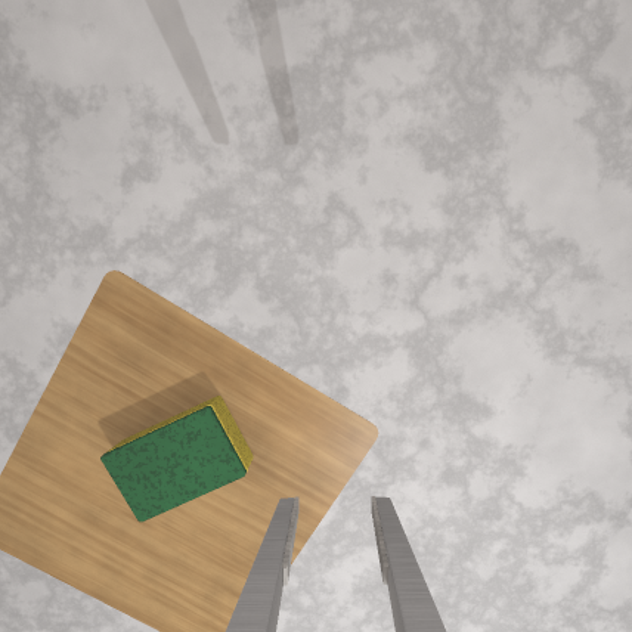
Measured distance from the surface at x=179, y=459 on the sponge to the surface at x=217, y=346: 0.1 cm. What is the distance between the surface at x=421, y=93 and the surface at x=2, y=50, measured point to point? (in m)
0.332 meters

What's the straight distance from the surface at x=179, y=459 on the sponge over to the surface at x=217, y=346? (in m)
I think there's been a mix-up: it looks like 0.1 meters, not 0.1 cm.

